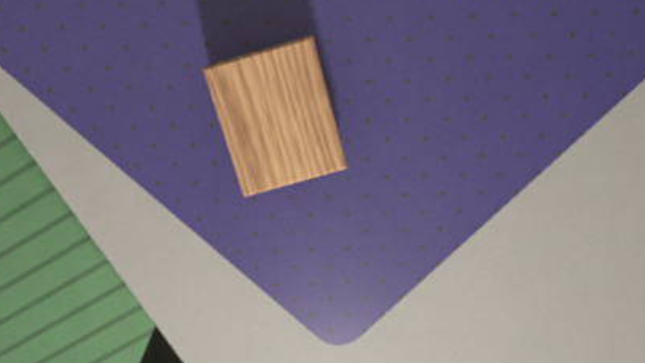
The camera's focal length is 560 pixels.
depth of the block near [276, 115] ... 25.6 cm
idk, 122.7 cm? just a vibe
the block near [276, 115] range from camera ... 25.6 cm
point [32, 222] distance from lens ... 92.3 cm
